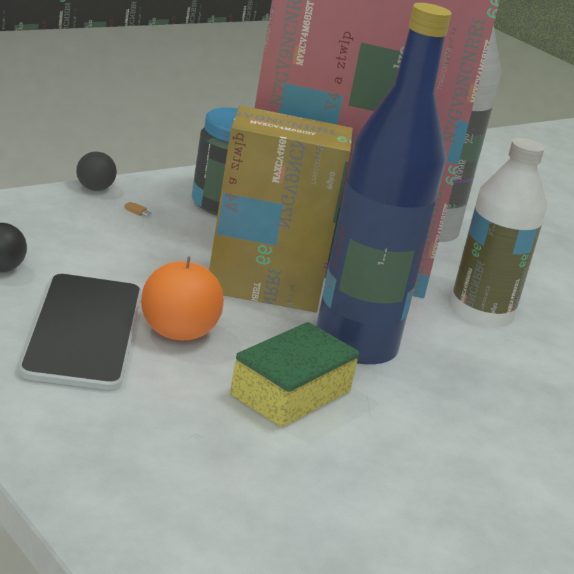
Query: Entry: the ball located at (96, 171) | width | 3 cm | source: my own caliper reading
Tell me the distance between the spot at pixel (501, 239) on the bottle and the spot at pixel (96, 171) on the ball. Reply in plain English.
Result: A straight line from the spot at pixel (501, 239) on the bottle to the spot at pixel (96, 171) on the ball would be 32 cm long.
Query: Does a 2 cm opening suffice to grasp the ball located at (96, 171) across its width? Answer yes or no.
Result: No
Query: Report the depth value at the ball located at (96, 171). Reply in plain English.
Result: The distance from the camera to the ball located at (96, 171) is 92 cm.
